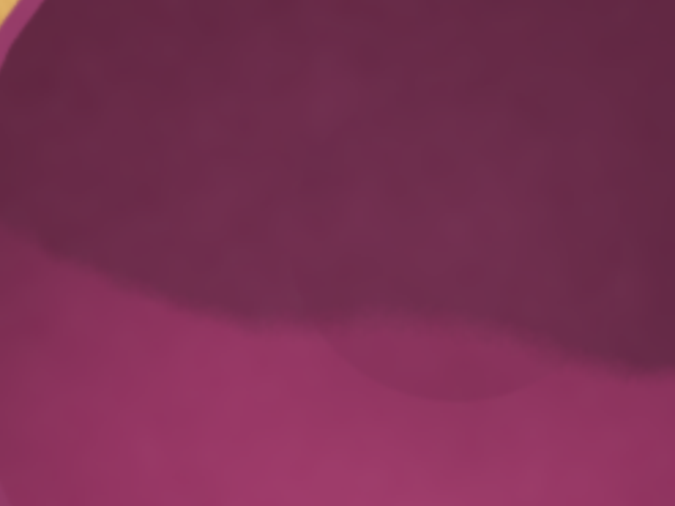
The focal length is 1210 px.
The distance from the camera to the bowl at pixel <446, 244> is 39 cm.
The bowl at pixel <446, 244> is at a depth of 39 cm.
